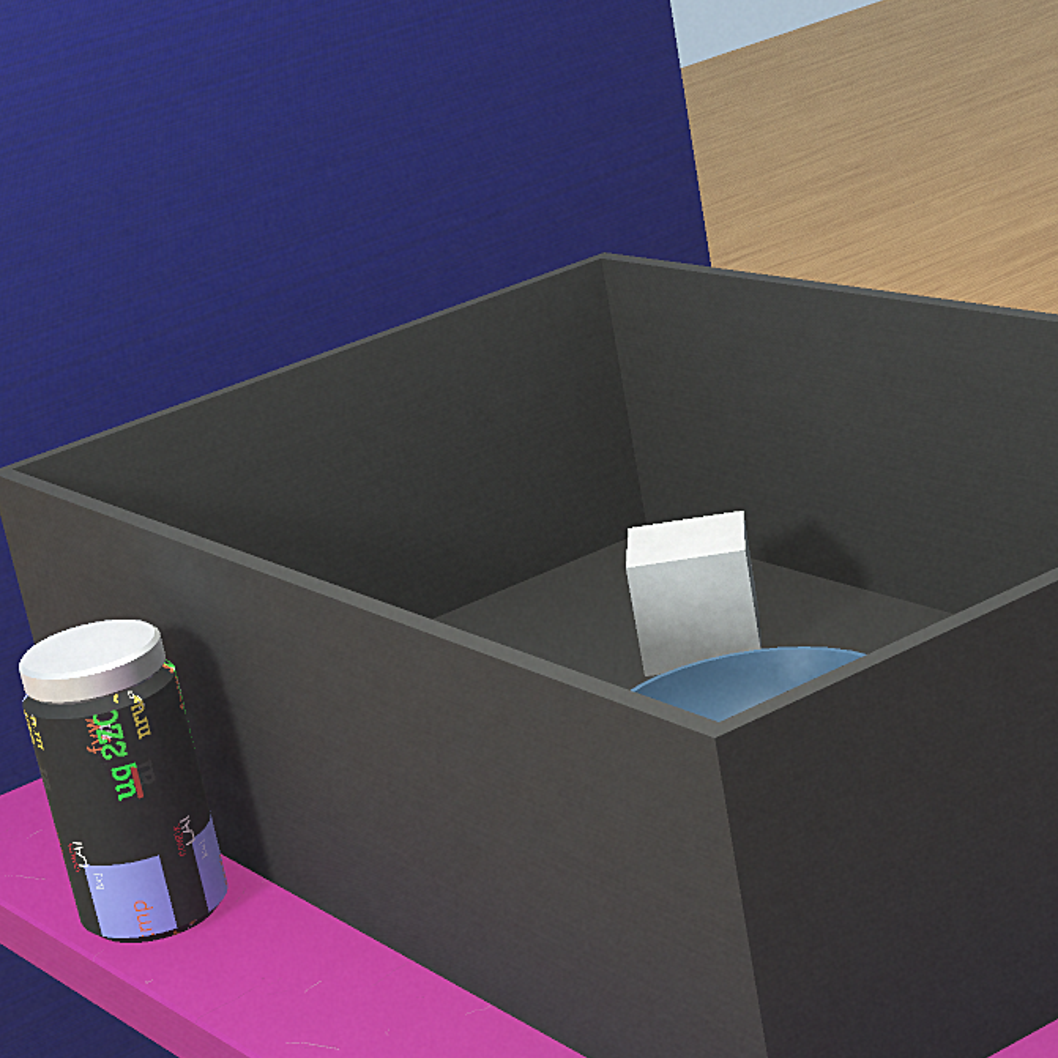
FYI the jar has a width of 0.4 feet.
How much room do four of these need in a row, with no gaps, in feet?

1.6 feet

